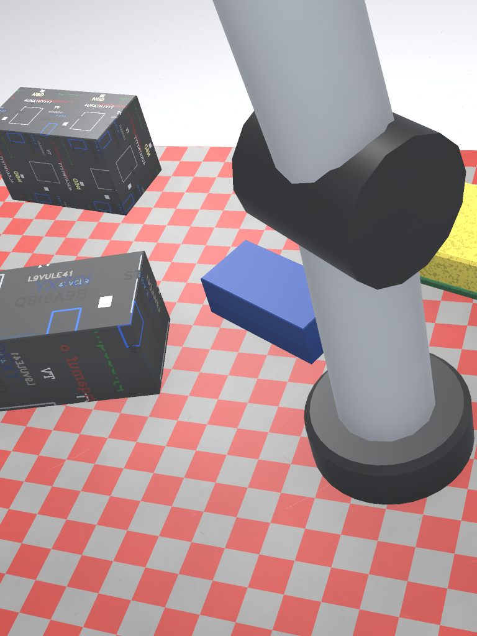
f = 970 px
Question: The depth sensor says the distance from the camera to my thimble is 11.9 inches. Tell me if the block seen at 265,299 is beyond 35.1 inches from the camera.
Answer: No

